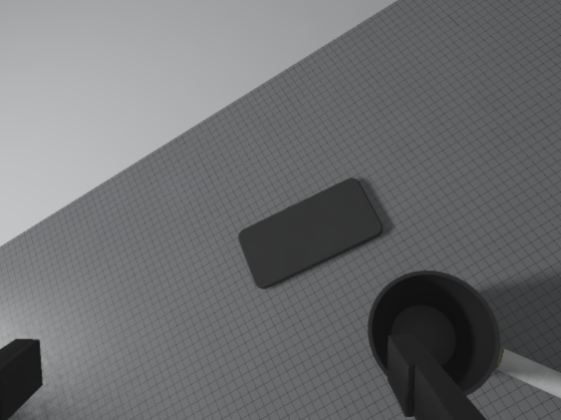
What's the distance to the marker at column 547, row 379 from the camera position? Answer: 34.6cm.
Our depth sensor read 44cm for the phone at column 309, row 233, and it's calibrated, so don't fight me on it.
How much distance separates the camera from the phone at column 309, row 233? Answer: 44cm.
